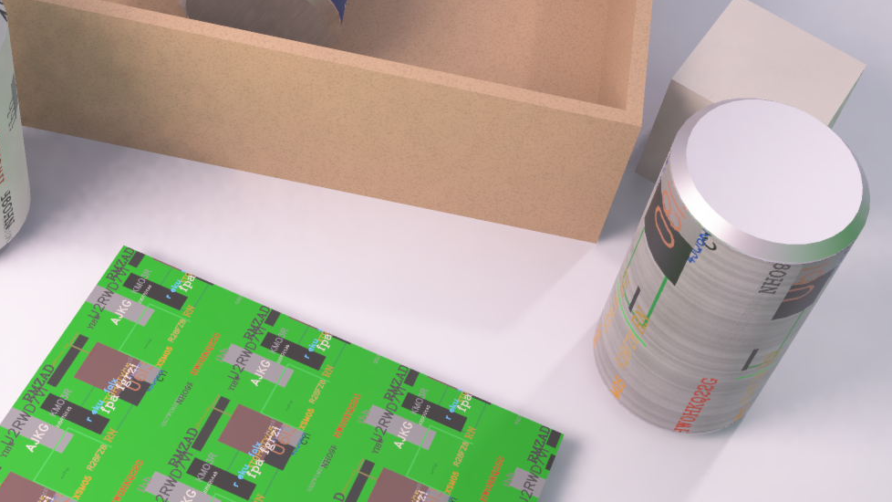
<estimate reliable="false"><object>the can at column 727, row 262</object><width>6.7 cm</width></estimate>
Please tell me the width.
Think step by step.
Distance ≈ 49.3 cm
Edges: (642, 215), (806, 318)
Size in the image = sqrt((806 - 642)^2 + (318 - 215)^2) = 194 px
Focal length ≈ 1490 px
True size = distance * size in the image / focal length = 49.3 * 194 / 1490 = 6.4 cm
